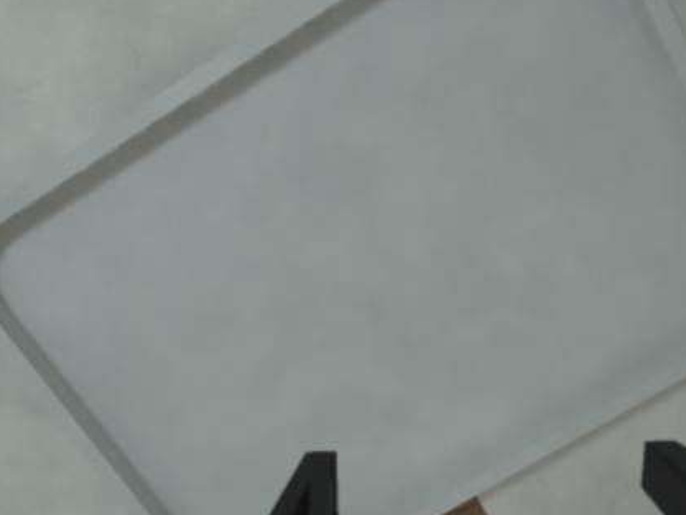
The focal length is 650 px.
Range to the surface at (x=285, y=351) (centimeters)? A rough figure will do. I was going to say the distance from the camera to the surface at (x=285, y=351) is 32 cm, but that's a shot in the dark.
26

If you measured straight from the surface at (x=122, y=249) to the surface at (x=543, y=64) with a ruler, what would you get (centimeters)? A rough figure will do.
17

